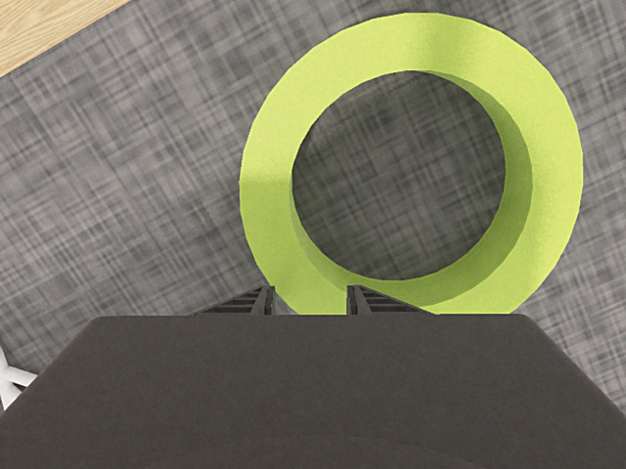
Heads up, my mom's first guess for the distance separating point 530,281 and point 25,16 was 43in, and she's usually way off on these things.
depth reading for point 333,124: 7in
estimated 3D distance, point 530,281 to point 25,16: 46in
